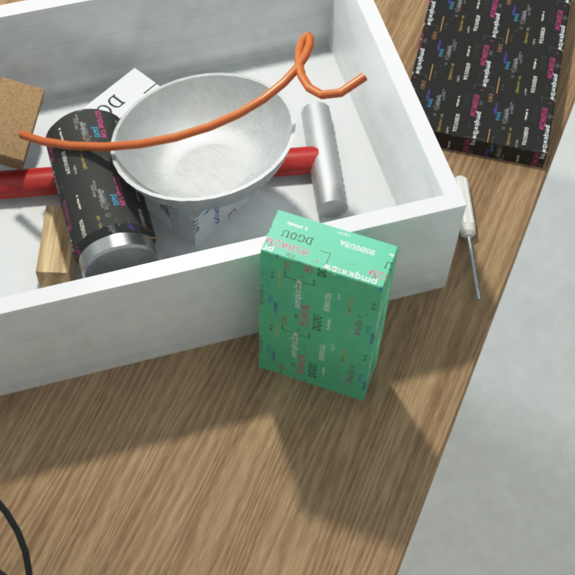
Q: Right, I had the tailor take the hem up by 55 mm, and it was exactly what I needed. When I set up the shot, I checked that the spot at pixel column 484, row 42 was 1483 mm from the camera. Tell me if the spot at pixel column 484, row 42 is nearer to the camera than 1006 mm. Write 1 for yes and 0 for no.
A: 0
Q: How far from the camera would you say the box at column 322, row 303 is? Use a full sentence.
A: The camera is separated from the box at column 322, row 303 by 1124 mm.
